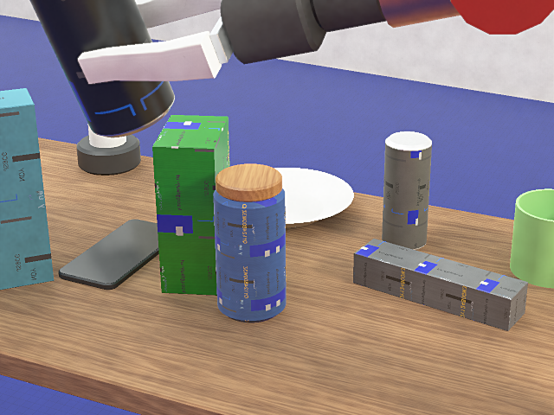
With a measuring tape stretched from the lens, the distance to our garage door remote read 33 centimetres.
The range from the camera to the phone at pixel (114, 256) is 121 centimetres.
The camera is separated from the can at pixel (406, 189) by 119 centimetres.
